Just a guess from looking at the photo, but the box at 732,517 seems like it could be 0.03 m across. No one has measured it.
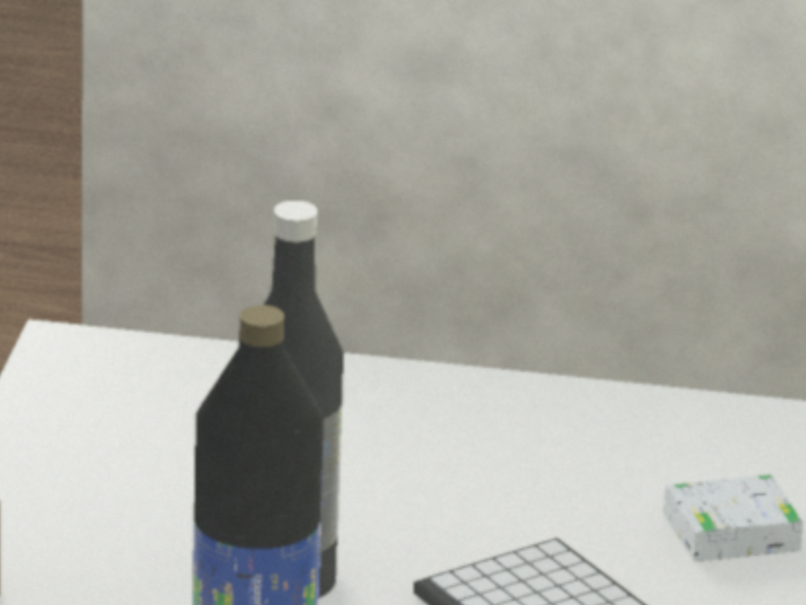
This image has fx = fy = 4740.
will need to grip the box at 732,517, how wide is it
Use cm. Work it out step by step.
Depth ≈ 355.5 cm
Edge pixels: (669, 524), (795, 511)
Apparent size = √((795 - 669)² + (524 - 511)²) = 127 px
Physical size = depth · apparent size / focal length = 355.5 · 127 / 4740 = 9.5 cm
